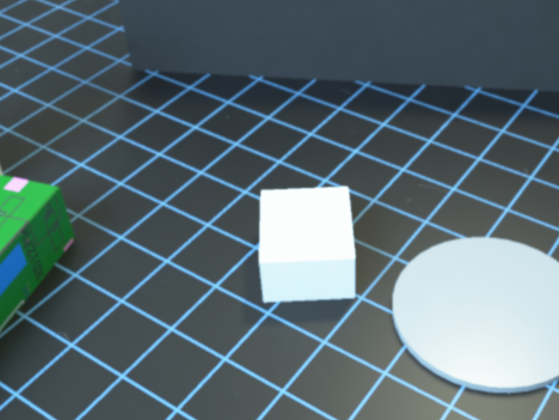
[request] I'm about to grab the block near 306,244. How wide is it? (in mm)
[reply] 45 millimeters
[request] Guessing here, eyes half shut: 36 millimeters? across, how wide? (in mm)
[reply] 45 millimeters
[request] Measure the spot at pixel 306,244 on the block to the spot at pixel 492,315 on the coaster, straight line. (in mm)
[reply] 96 millimeters
